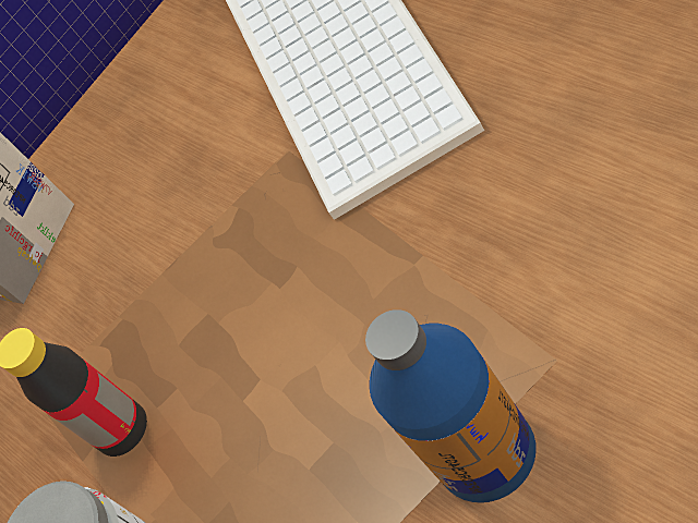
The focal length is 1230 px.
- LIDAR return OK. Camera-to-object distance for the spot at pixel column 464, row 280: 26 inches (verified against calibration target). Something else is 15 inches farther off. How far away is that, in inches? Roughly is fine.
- 41 inches
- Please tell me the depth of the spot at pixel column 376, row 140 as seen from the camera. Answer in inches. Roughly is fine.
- roughly 28 inches
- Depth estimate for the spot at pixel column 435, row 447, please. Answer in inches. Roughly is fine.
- roughly 21 inches
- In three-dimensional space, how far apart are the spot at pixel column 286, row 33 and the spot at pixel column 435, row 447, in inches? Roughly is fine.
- roughly 14 inches
